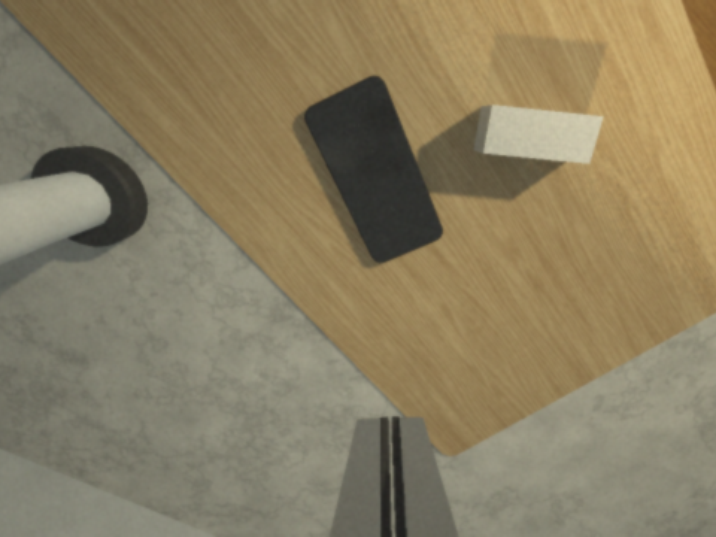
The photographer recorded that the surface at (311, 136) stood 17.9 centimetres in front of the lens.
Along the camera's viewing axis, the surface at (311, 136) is 17.9 centimetres out.
